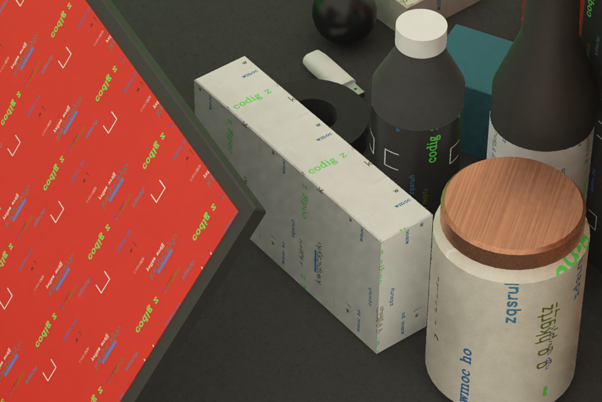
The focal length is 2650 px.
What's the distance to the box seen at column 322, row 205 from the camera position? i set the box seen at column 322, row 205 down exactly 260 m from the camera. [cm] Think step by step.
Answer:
260 m can't be right, so I'll go by the picture.
True size ≈ 19.1 cm
Opposite edges: (194, 93), (427, 304)
Size in the image = √((427 − 194)² + (304 − 93)²) = 314 px
Depth = focal length × true size / size in the image = 2650 × 19.1 / 314 = 161.2 cm
